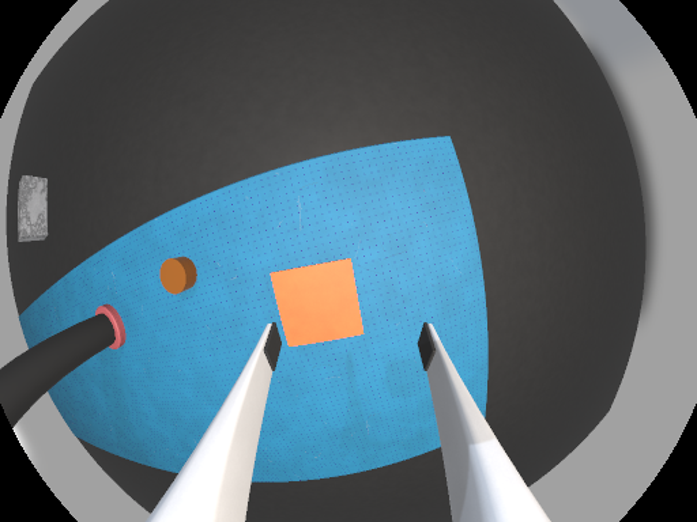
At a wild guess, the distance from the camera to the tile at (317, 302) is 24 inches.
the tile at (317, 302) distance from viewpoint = 12.1 inches.
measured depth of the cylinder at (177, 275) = 10.3 inches.
